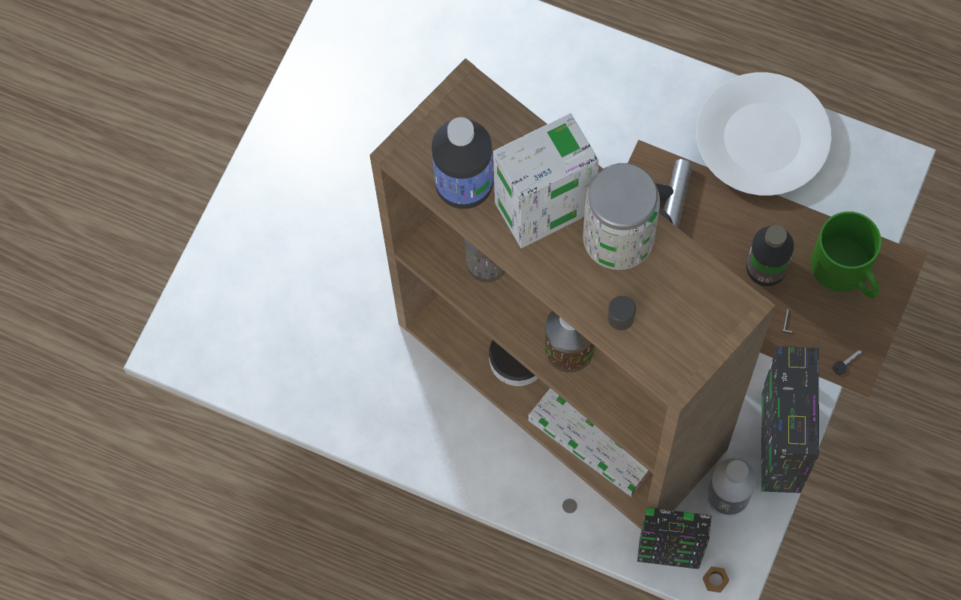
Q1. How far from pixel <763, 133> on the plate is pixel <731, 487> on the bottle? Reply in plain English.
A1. Straight-line distance, pixel <731, 487> on the bottle to pixel <763, 133> on the plate: 0.6m.

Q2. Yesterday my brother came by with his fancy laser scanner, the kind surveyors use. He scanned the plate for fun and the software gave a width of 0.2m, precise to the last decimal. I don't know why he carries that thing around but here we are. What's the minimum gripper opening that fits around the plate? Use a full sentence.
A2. Width-wise, the plate comes in at 0.2m.

